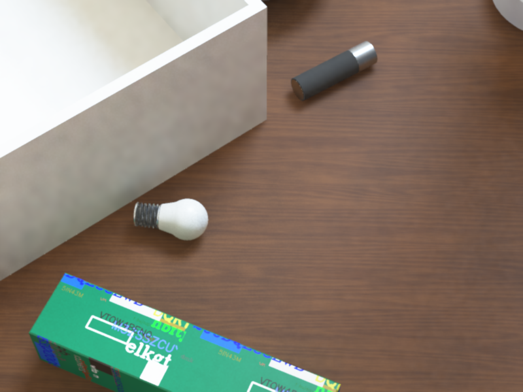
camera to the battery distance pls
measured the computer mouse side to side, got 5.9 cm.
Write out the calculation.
Real size: about 1.8 cm
Edges: (328, 59), (339, 81)
Size in the image = sqrt((339 - 328)^2 + (81 - 59)^2) = 25 px
Focal length: about 1100 px
Depth = focal length * real size / size in the image = 1100 * 1.8 / 25 = 79.2 cm
